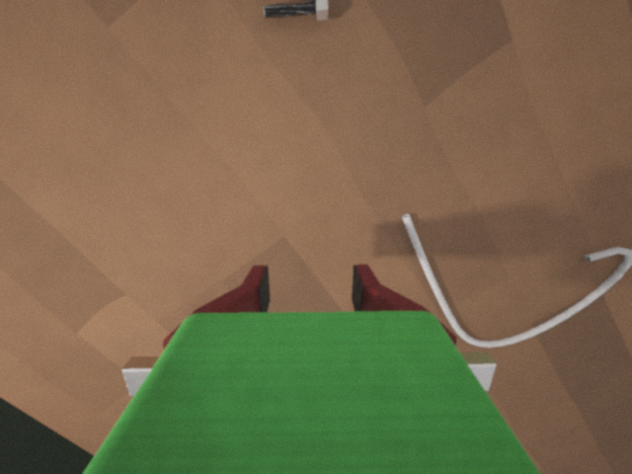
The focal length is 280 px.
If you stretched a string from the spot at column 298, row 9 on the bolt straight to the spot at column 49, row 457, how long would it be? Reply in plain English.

The segment joining the spot at column 298, row 9 on the bolt and the spot at column 49, row 457 has a length of 20.5 in.

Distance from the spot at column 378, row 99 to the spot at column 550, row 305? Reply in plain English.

Going straight from the spot at column 550, row 305 to the spot at column 378, row 99 covers 7.9 in.

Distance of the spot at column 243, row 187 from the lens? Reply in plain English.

The camera sees the spot at column 243, row 187 at a depth of 6.9 in.

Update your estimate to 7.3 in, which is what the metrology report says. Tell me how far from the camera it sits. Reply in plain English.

Seen from the camera, the spot at column 243, row 187 lies at a depth of 7.3 in.

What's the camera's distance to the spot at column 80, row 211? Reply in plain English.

In camera coordinates, the spot at column 80, row 211 has a depth of 7.4 in.

